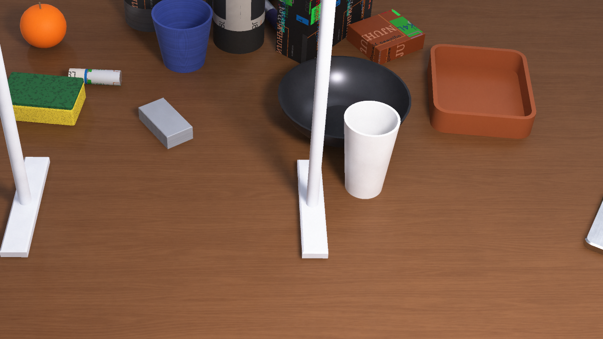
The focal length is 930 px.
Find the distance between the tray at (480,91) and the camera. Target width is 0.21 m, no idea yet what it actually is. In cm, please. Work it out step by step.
Physical size ≈ 14.2 cm
Edges: (428, 87), (533, 95)
Apparent size = √((533 − 428)² + (95 − 87)²) = 105 px
Distance from the camera = focal length × physical size / apparent size = 930 × 14.2 / 105 = 125.8 cm
